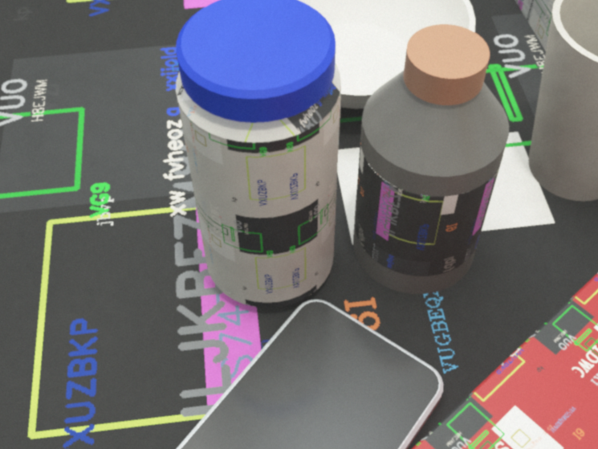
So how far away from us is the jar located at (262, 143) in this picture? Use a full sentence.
Seen from the camera, the jar located at (262, 143) lies at a depth of 270 millimetres.
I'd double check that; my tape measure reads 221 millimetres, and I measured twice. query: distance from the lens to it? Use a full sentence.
The scene depth at the jar located at (262, 143) is 221 millimetres.
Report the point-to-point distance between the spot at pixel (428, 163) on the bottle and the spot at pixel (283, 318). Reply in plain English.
Straight-line distance, the spot at pixel (428, 163) on the bottle to the spot at pixel (283, 318): 86 millimetres.
